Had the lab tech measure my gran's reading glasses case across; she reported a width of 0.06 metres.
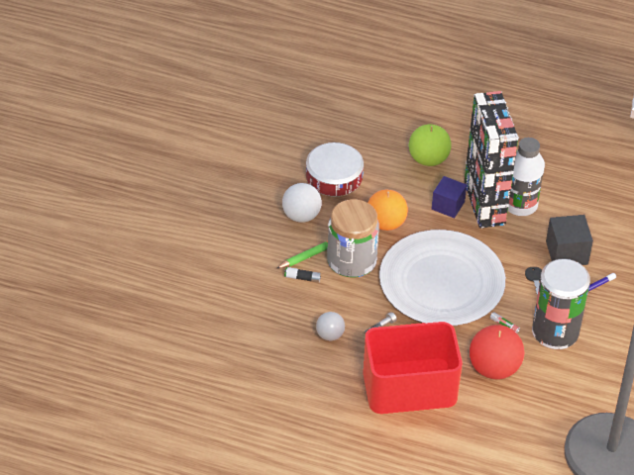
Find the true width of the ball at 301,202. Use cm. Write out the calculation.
Distance from the camera ≈ 263.4 cm
Edge pixels: (282, 202), (320, 202)
Apparent span = 320 - 282 = 38 px
Focal length ≈ 1830 px
Actual span = distance from the camera · apparent span / focal length = 263.4 · 38 / 1830 = 5.5 cm
